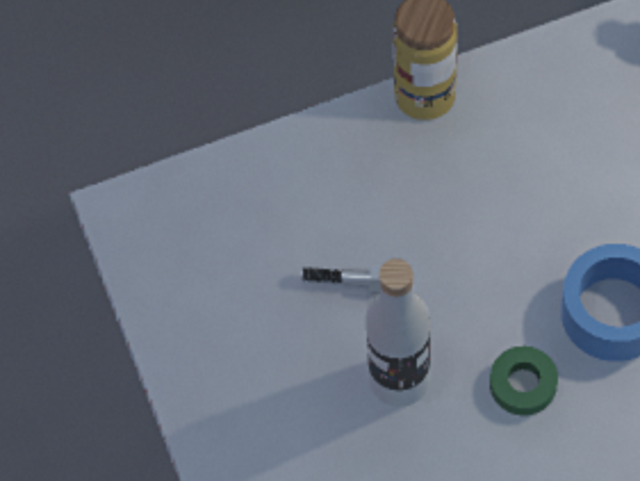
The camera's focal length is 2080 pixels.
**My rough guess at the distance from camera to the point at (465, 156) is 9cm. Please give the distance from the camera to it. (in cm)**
216cm.

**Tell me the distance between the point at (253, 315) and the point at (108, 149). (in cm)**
117cm.

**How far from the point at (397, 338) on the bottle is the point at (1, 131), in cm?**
147cm.

